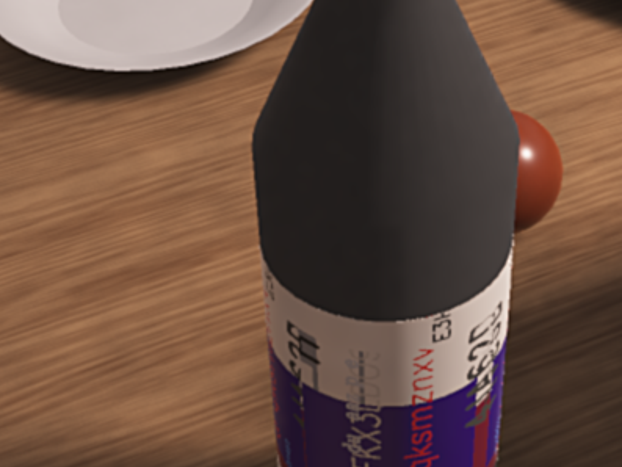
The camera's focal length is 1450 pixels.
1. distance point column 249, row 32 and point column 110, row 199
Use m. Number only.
0.133
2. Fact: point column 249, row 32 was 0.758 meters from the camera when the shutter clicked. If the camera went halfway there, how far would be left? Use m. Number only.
0.379
